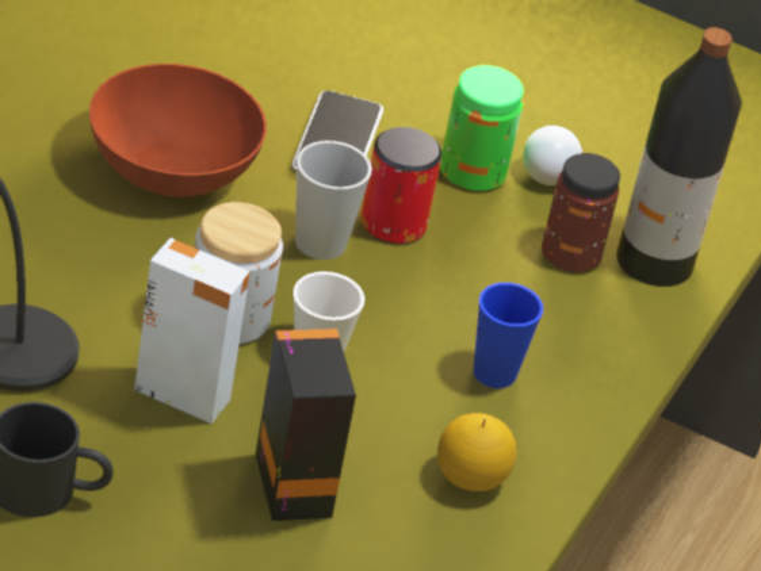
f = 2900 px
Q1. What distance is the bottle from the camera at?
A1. Estimated at 10.1ft.

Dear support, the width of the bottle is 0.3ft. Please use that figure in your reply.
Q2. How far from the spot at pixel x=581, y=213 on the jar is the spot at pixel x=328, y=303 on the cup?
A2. 1.1ft

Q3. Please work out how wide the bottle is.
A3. It's 0.3ft, as stated.

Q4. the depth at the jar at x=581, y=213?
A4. It's 11ft away.

